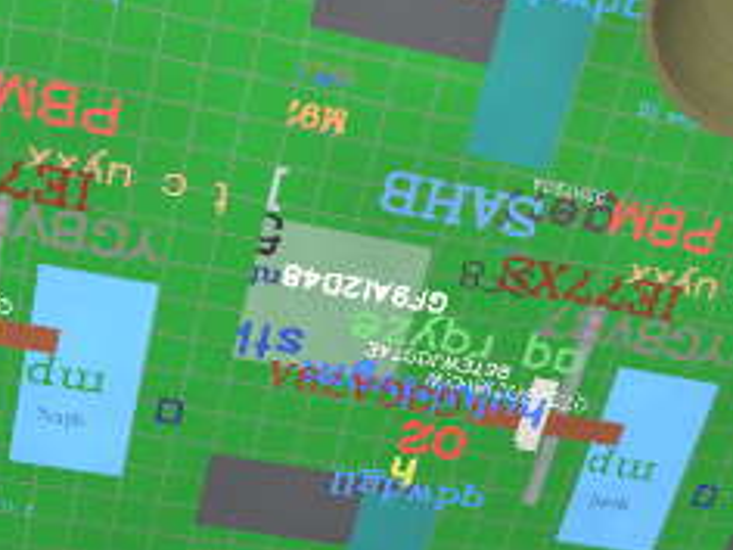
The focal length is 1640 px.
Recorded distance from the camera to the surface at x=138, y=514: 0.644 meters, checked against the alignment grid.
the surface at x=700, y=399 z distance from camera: 0.622 meters.
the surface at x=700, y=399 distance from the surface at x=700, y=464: 0.032 meters.
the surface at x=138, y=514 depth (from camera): 0.644 meters.
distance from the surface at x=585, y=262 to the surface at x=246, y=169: 0.125 meters.
